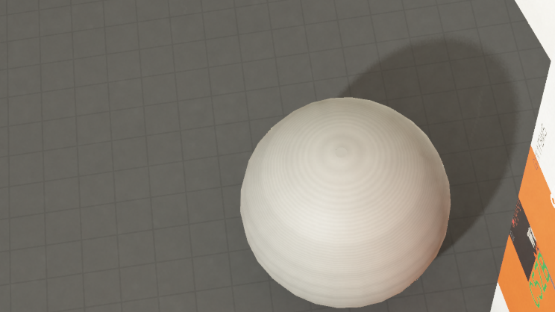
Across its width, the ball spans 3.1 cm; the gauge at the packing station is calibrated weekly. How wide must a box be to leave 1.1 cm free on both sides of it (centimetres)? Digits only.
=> 5.3
